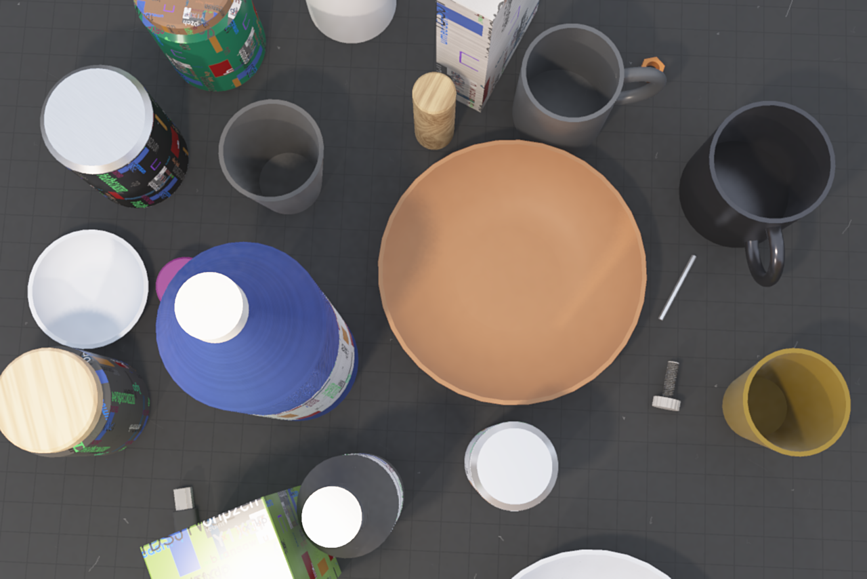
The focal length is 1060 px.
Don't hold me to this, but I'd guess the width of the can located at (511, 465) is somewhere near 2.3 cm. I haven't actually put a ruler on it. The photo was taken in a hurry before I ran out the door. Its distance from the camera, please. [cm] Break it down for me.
Real span ~ 5.5 cm
Edges: (480, 432), (545, 497)
Apparent span = sqrt((545 - 480)**2 + (497 - 432)**2) = 92 px
Distance from the camera = focal length * real span / apparent span = 1060 * 5.5 / 92 = 63.4 cm
